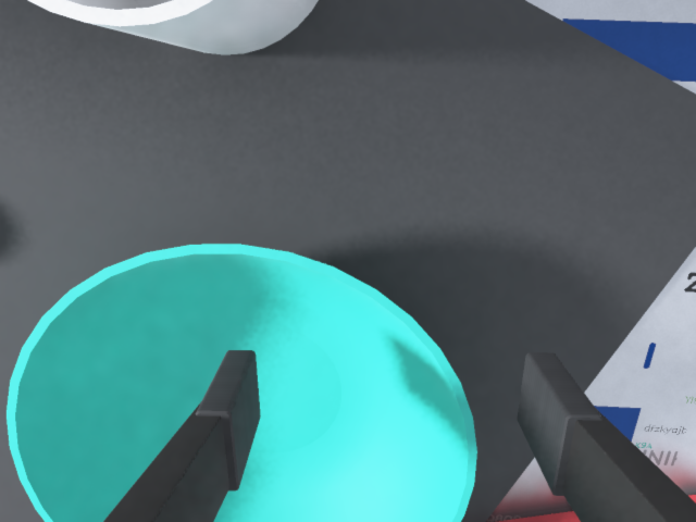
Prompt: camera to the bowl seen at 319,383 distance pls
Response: The depth is 0.21 m.

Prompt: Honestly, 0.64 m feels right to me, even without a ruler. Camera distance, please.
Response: Roughly 0.21 m from the viewpoint.

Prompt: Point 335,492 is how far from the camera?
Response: The camera is 0.22 m from point 335,492.

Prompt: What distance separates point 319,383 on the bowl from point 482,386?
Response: It's about 0.07 m.

